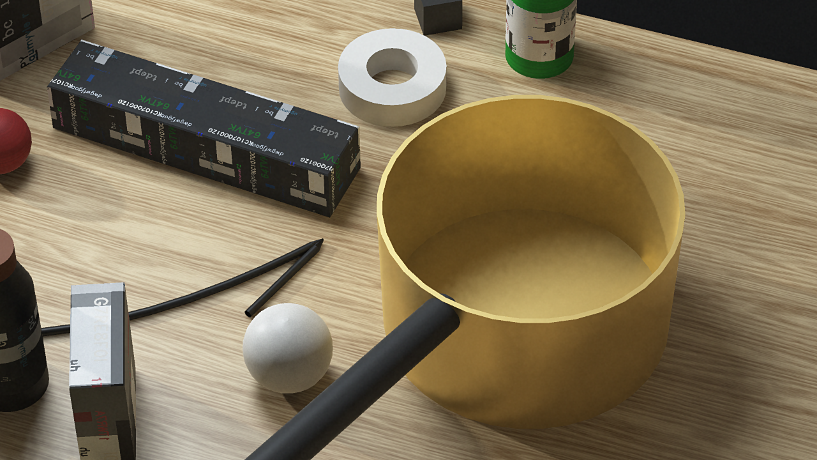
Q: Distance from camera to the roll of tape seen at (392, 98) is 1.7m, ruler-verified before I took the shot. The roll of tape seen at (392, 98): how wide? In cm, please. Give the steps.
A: Distance ≈ 170.0 cm, as given
Opposite edges: (338, 77), (445, 77)
Apparent size = 445 - 338 = 107 px
Focal length ≈ 2730 px
Physical size = distance × apparent size / focal length = 170.0 × 107 / 2730 = 6.7 cm
